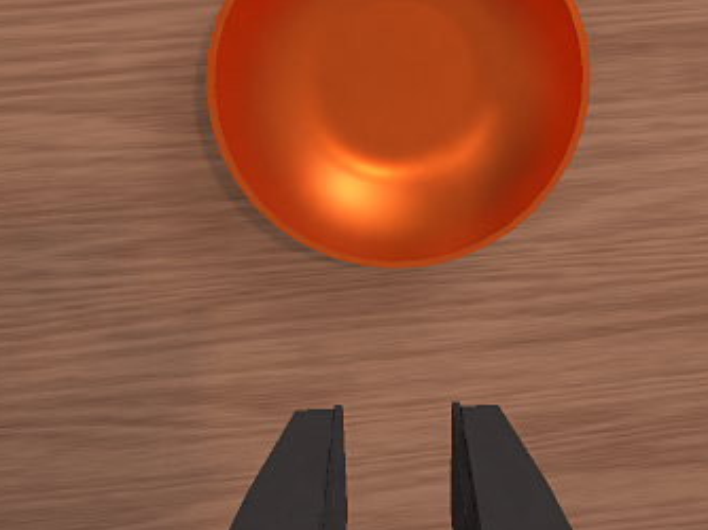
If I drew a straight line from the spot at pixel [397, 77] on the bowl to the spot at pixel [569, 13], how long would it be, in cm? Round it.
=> about 7cm
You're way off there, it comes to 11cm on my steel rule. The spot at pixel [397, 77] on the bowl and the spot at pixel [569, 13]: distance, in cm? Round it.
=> 11cm
